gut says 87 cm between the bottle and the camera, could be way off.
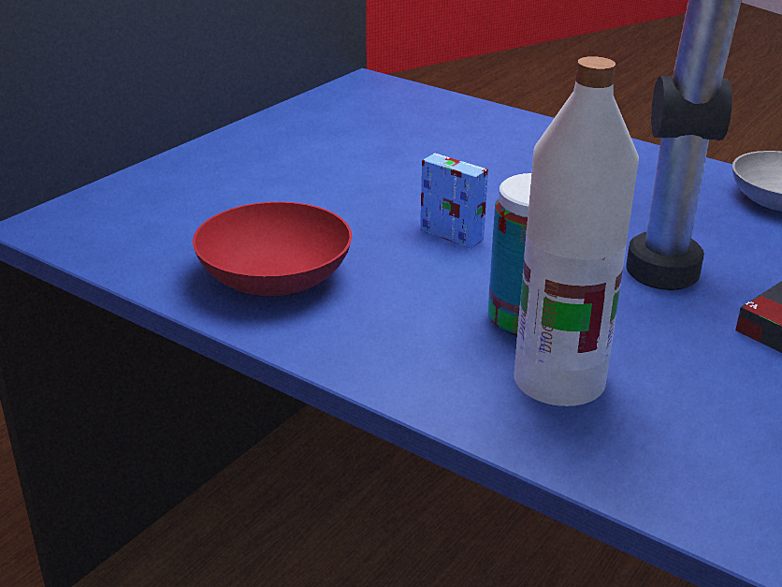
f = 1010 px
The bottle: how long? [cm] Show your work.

Distance: about 86.6 cm
Edge pixels: (549, 404), (600, 57)
Apparent size = sqrt((600 - 549)^2 + (404 - 57)^2) = 351 px
Actual size = distance * apparent size / focal length = 86.6 * 351 / 1010 = 30.1 cm
